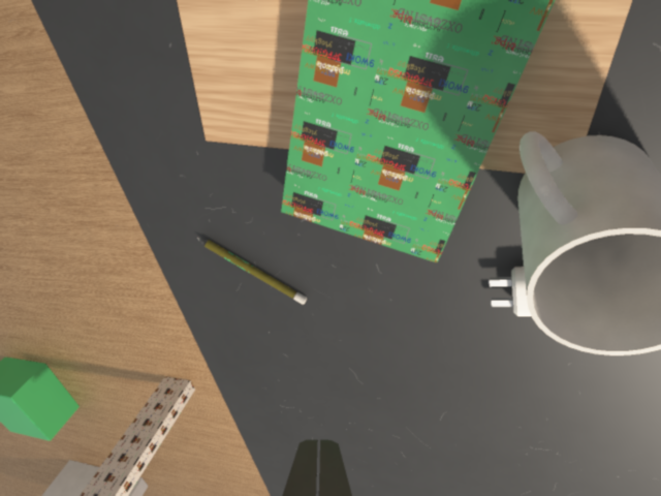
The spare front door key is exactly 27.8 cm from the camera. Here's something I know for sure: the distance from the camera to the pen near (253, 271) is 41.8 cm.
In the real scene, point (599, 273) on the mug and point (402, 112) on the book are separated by 16.1 cm, point to point.
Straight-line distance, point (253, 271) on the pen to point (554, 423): 33.1 cm.
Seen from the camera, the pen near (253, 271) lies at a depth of 41.8 cm.
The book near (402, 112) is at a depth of 27 cm.
